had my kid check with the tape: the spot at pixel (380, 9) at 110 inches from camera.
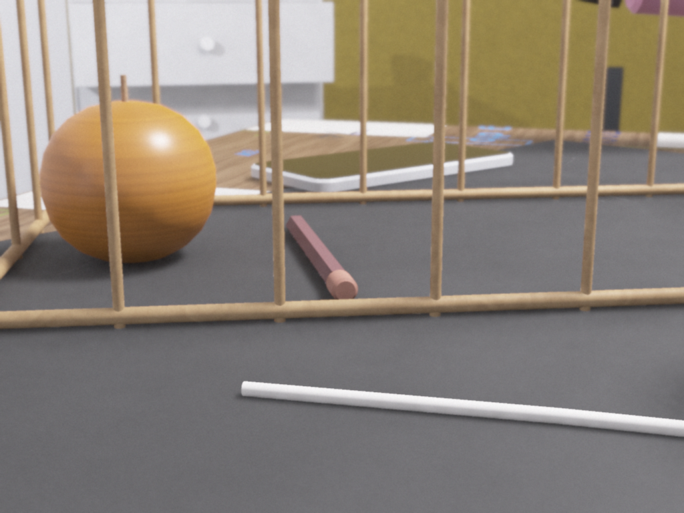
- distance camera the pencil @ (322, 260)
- 11.9 inches
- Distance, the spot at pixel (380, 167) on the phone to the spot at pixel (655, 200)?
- 5.2 inches
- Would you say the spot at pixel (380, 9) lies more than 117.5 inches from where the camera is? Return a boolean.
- false
